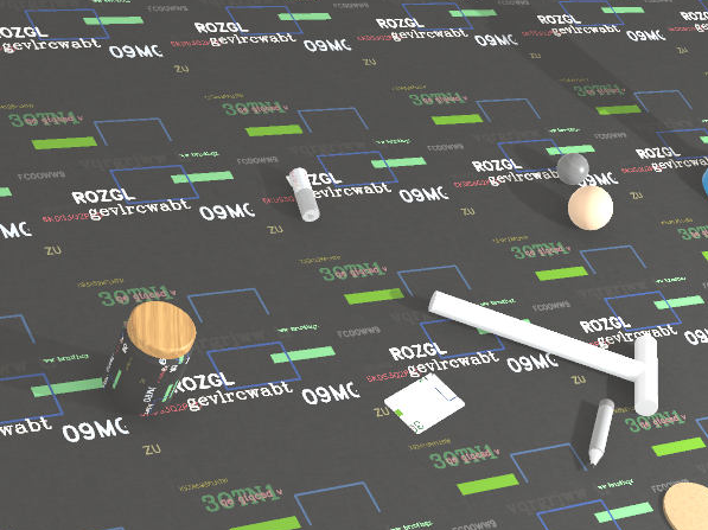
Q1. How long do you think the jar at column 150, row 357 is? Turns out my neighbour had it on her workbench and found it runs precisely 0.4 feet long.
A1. It's 0.4 feet.

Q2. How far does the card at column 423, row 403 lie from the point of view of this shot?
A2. Depth: 7.7 feet.

